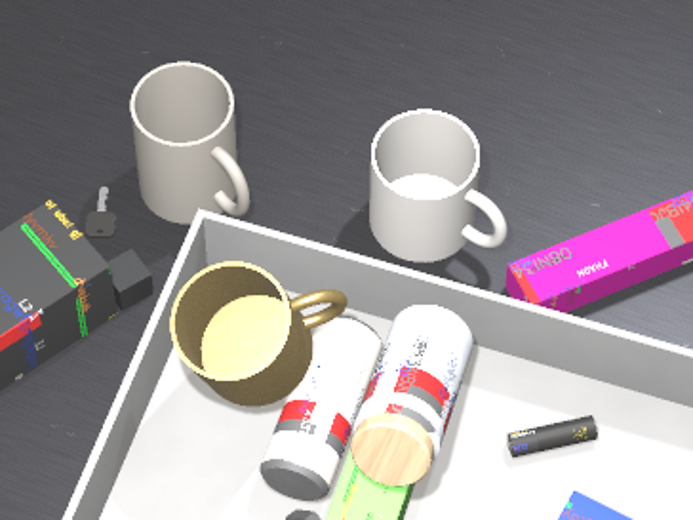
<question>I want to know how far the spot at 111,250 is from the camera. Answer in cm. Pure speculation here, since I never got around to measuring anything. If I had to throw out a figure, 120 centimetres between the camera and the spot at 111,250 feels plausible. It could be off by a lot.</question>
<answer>around 193 centimeters</answer>
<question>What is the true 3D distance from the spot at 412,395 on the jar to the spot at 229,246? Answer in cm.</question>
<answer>around 22 centimeters</answer>
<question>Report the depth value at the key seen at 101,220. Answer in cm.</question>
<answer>around 194 centimeters</answer>
